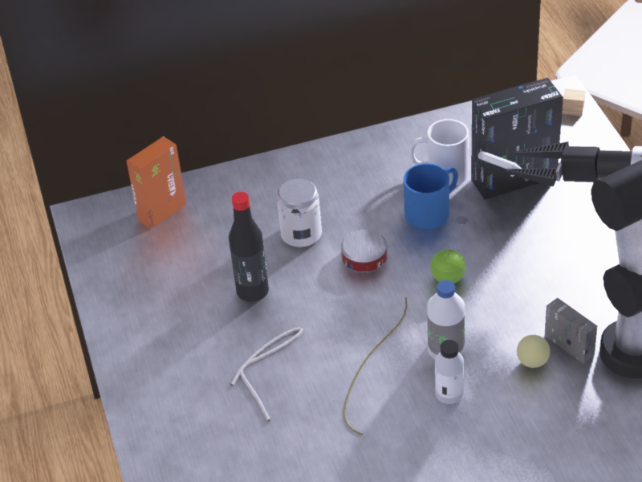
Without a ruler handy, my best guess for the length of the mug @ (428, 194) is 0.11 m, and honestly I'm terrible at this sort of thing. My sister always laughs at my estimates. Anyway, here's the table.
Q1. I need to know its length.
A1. 0.12 m

